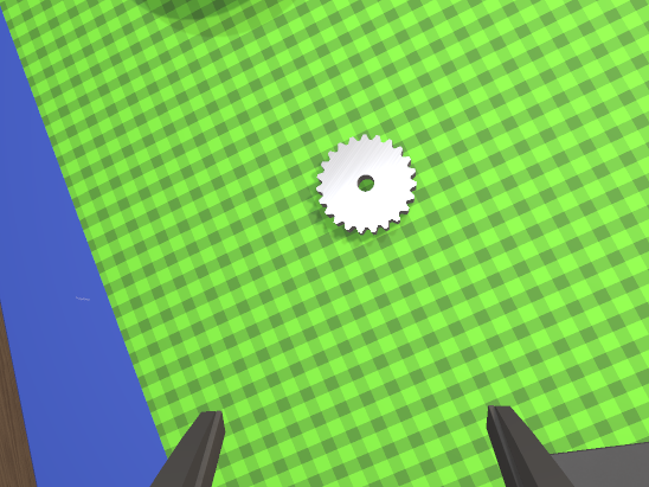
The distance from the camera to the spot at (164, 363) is 26 centimetres.
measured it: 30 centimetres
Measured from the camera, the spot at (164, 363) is 30 centimetres away.
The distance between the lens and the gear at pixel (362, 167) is 29 centimetres.
